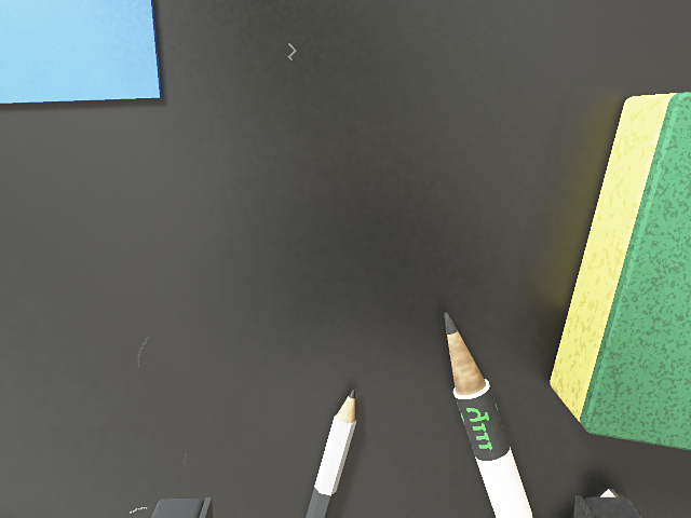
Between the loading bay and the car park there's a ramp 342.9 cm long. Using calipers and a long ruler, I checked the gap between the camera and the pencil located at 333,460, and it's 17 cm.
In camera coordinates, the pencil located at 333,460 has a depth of 17 cm.
